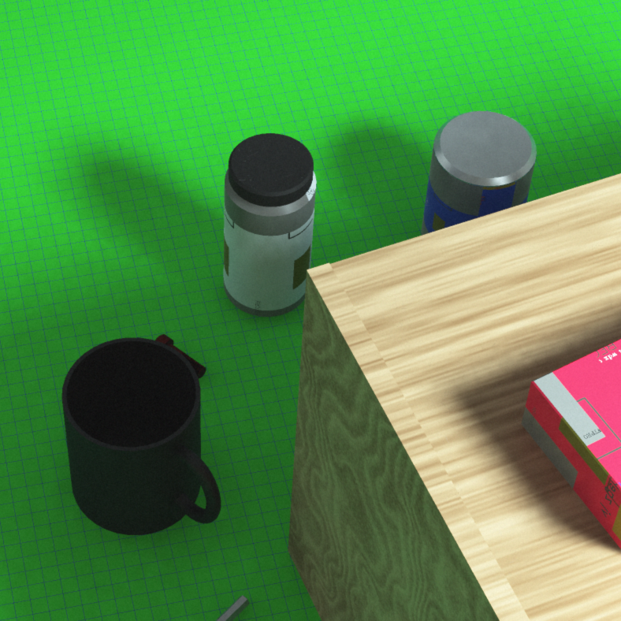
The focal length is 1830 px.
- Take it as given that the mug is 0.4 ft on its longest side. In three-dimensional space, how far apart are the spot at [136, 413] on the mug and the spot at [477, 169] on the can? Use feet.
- 0.9 ft
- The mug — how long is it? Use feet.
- 0.4 ft
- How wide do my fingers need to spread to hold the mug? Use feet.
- 0.3 ft
